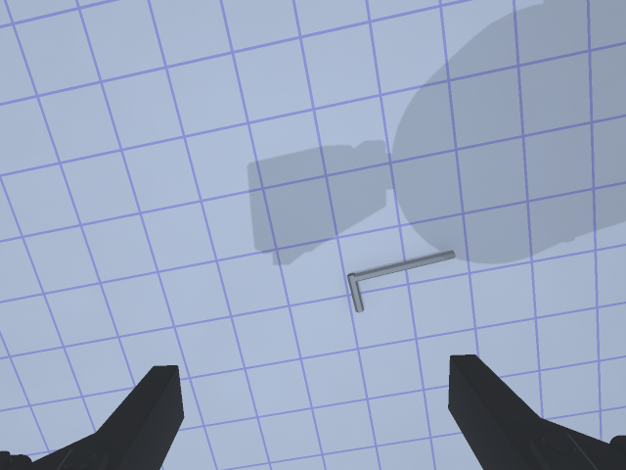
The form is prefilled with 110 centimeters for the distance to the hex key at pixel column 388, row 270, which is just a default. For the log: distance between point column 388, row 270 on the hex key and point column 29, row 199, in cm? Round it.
17
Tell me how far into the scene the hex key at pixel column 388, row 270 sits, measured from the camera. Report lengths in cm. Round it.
18
